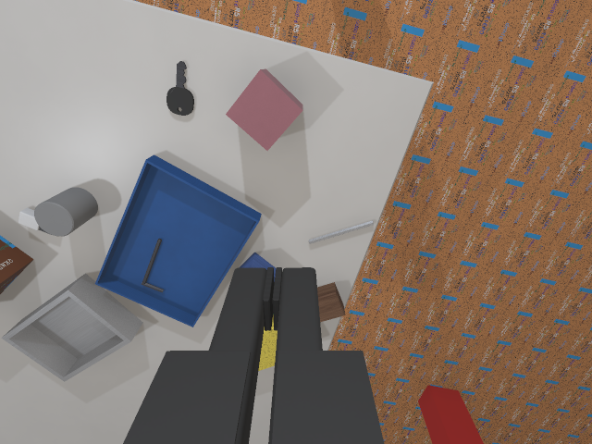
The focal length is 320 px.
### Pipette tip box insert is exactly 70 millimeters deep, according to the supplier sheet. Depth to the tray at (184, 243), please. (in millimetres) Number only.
360

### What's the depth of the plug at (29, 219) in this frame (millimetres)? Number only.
341

